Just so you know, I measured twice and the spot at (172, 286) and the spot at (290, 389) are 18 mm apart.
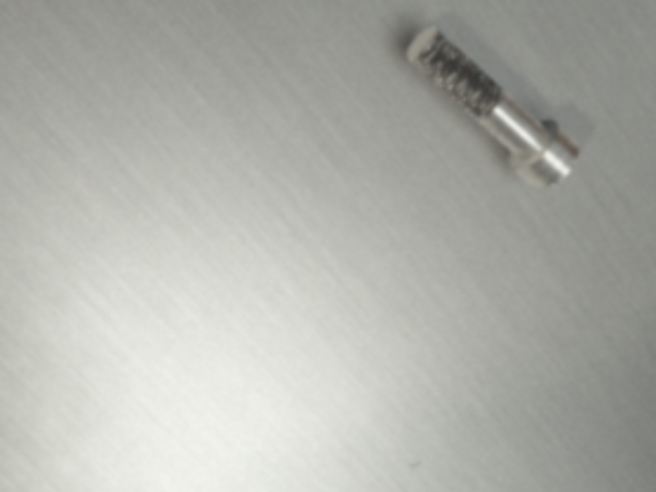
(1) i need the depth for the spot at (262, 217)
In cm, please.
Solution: The camera is 14.8 cm from the spot at (262, 217).
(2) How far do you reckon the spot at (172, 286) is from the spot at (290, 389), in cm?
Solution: I get 1.8 cm.
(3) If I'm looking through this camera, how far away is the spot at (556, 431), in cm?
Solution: 16.8 cm.
